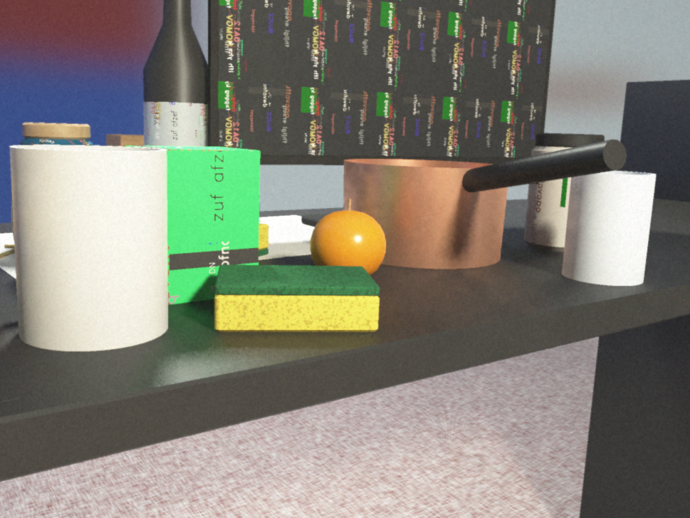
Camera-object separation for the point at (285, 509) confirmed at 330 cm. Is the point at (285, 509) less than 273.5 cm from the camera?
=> no
